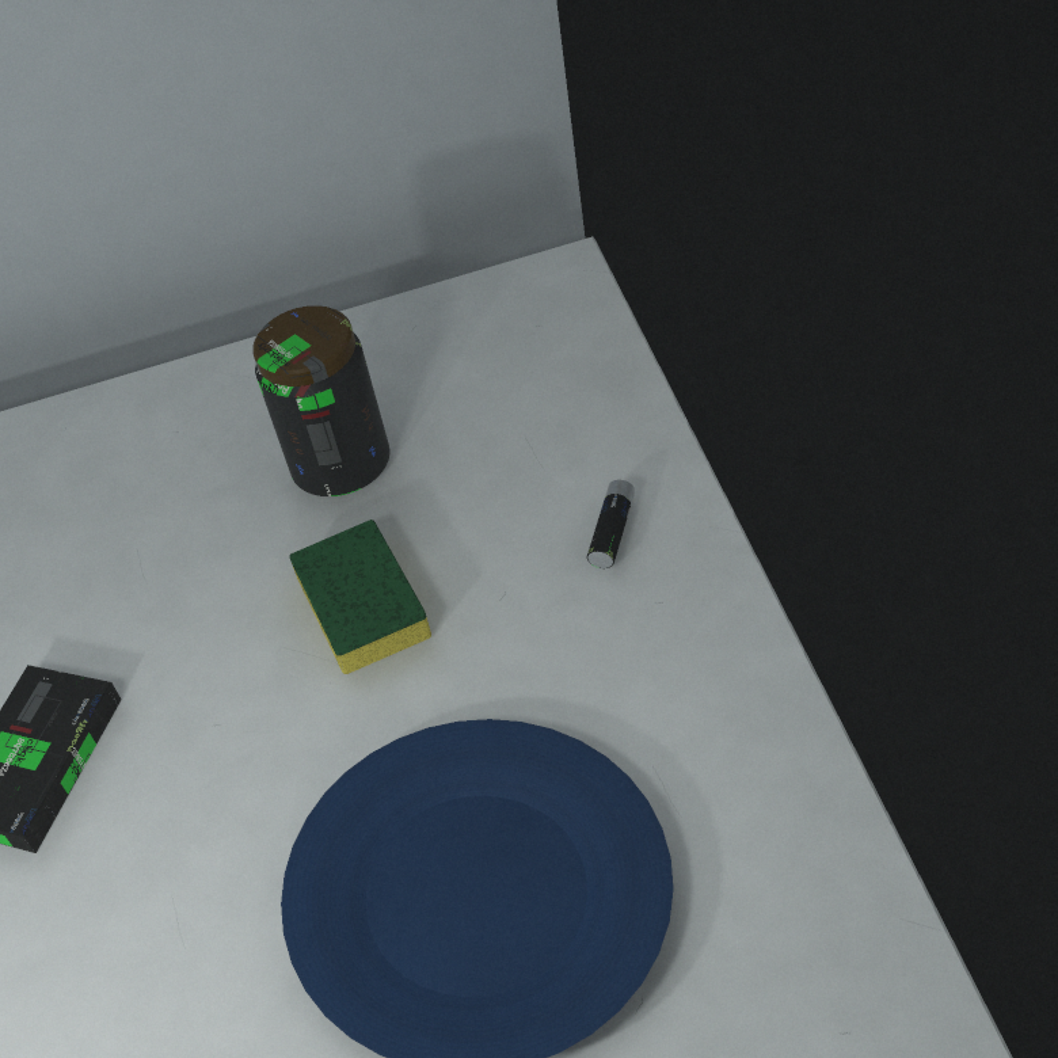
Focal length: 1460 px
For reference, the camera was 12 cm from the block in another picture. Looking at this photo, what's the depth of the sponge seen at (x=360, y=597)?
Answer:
approx. 96 cm
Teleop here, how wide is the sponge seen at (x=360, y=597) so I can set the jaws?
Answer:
approx. 6 cm
